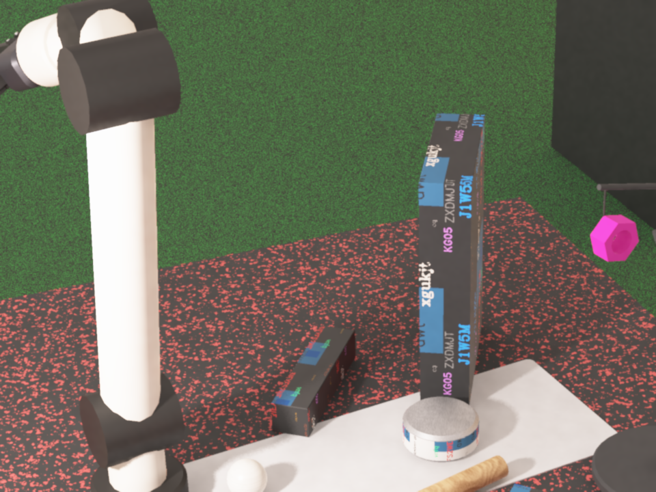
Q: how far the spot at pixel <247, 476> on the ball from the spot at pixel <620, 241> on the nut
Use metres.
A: 0.47
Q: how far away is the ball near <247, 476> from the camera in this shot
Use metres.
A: 1.61
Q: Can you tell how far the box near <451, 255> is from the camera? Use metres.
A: 1.68
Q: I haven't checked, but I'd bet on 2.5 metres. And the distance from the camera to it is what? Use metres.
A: 1.68
